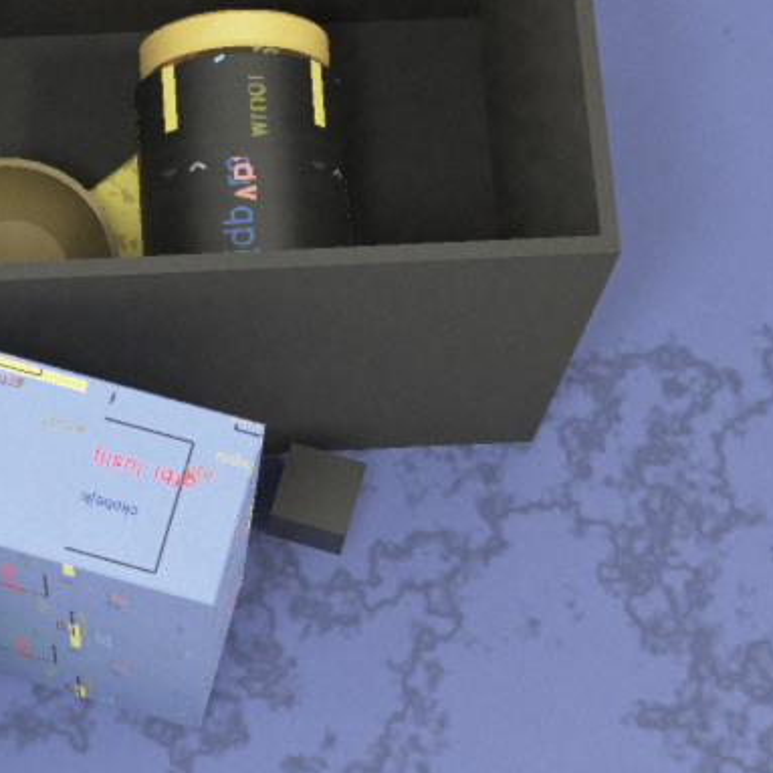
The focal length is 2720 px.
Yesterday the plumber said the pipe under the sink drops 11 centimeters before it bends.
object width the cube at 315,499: 3 centimeters.
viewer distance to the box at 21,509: 90 centimeters.
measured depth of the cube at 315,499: 109 centimeters.
